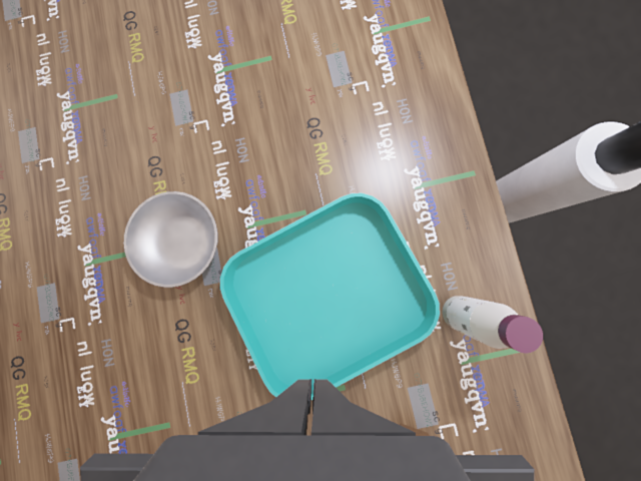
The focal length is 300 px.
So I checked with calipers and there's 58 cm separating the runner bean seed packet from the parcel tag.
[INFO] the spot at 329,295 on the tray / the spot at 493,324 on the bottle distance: 19 cm
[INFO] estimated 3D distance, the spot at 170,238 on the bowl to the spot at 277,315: 18 cm
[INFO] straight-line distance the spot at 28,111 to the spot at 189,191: 28 cm
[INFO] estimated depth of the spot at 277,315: 40 cm
